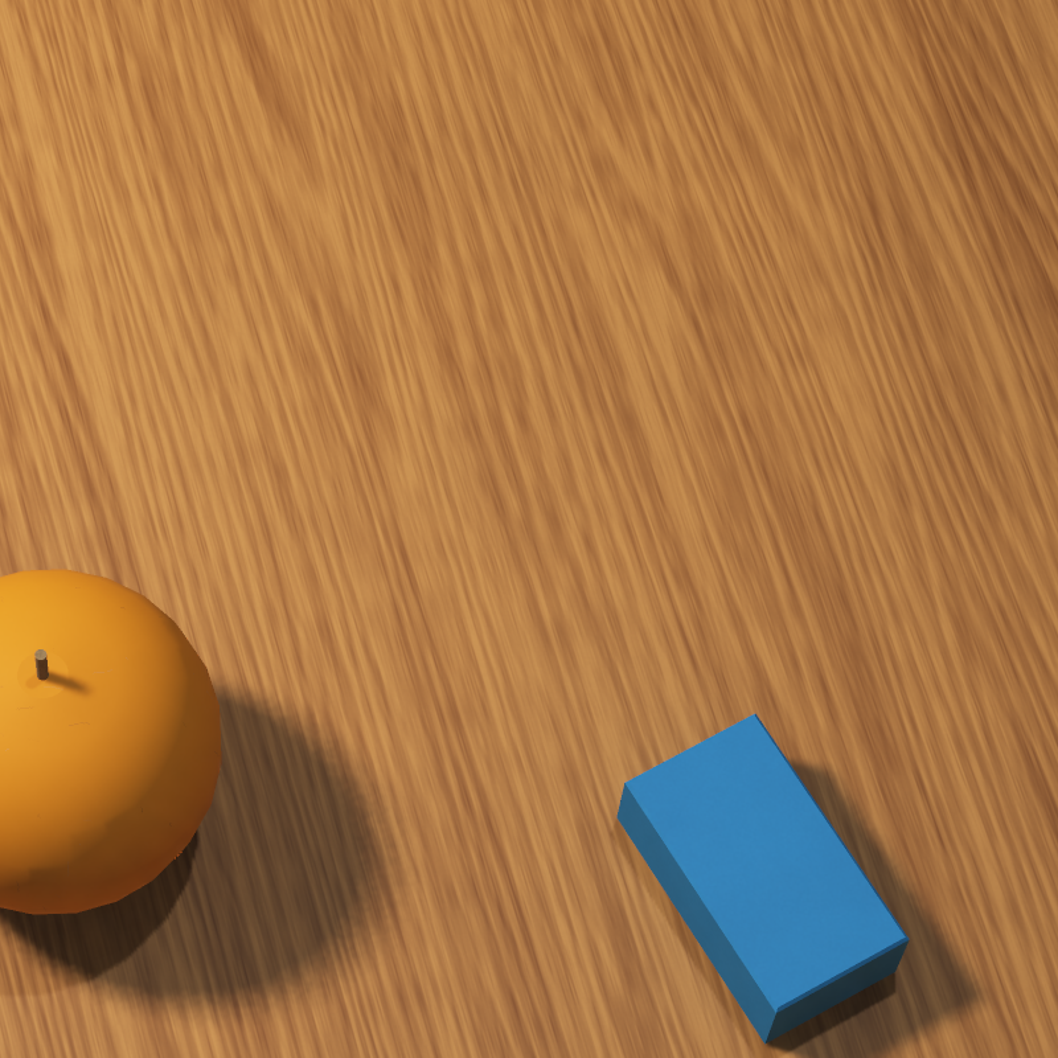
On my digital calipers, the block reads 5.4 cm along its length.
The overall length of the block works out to 5.4 cm.
